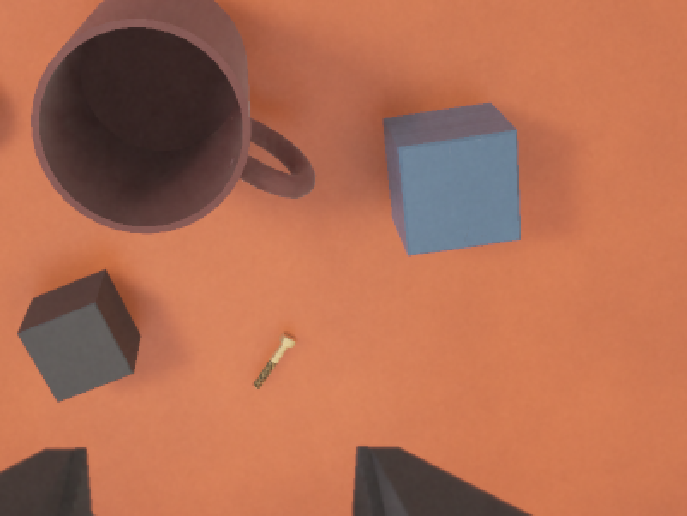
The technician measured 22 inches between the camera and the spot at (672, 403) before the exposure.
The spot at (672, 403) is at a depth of 22 inches.
